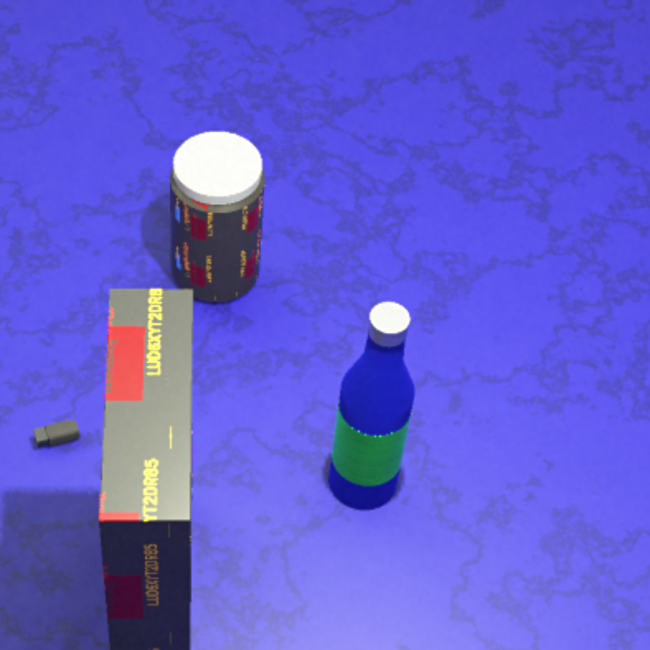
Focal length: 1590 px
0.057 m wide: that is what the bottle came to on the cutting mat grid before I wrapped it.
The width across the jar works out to 0.08 m.
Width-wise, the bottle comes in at 0.057 m.
